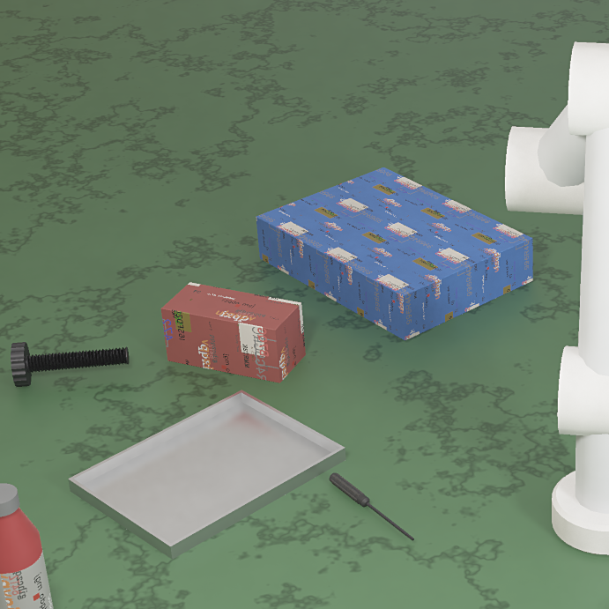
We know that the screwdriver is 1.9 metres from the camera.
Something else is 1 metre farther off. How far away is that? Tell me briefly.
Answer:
It works out to 2.9 metres.
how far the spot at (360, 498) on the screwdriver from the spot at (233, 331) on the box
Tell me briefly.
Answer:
I get 0.33 metres.
